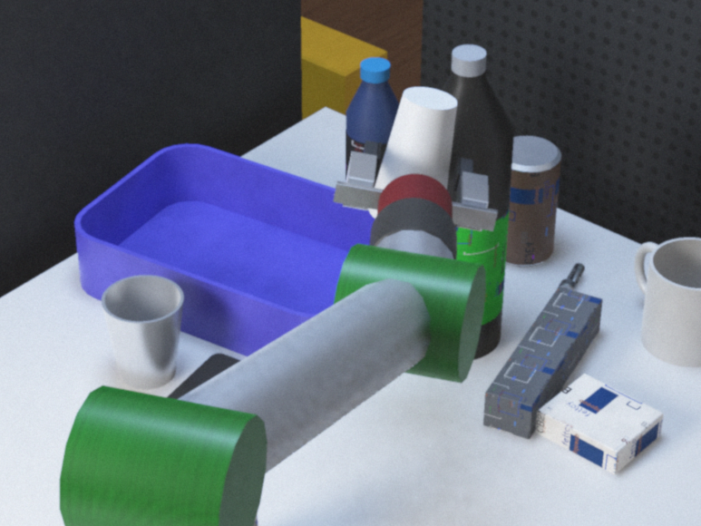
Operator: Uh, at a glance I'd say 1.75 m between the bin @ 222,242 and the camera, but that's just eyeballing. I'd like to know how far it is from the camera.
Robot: About 1.98 m.
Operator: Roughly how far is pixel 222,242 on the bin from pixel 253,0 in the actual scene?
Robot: About 0.3 m.
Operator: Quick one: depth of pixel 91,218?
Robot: About 1.91 m.
